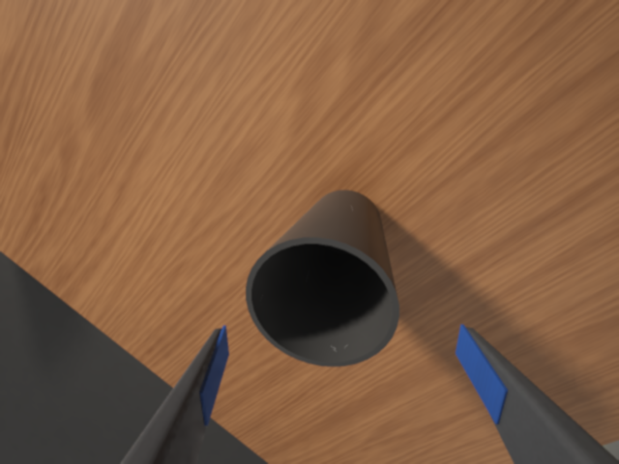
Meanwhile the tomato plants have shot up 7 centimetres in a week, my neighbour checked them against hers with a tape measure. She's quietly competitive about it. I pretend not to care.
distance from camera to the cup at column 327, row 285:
23 centimetres
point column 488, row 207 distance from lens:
22 centimetres
